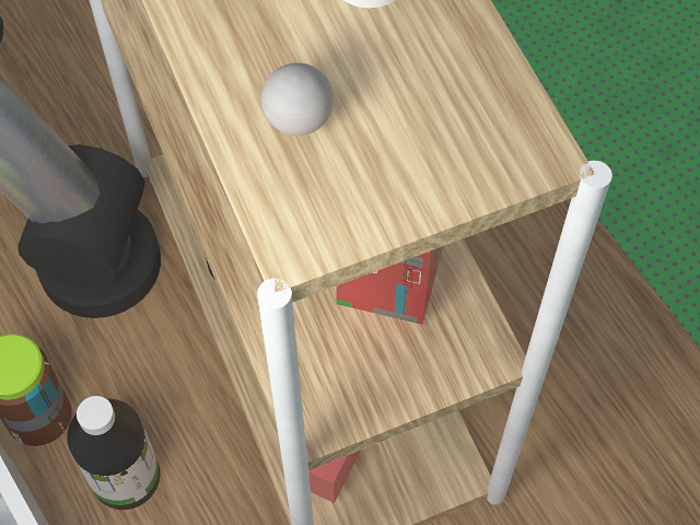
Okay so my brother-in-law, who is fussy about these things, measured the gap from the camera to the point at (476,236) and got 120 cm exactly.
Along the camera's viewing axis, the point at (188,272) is 116.5 cm out.
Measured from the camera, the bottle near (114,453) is 98 cm away.
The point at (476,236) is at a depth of 120 cm.
